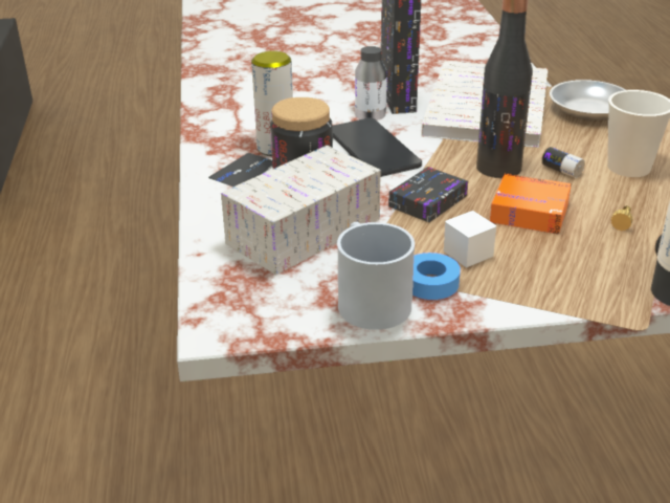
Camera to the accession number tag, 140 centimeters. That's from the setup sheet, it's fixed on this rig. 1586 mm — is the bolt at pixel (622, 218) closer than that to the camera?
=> Yes
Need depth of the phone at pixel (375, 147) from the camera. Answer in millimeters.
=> 1234 mm
